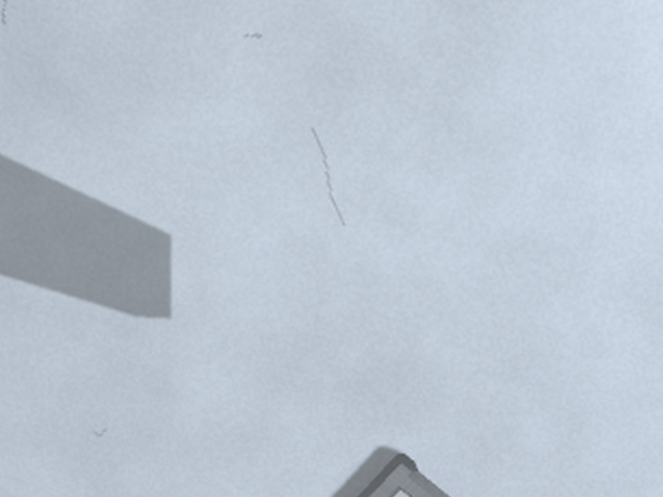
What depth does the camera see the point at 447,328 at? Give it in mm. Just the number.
225
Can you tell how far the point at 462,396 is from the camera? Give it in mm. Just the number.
228
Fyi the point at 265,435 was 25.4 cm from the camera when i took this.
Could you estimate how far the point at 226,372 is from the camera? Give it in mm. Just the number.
252
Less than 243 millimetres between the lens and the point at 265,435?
nope
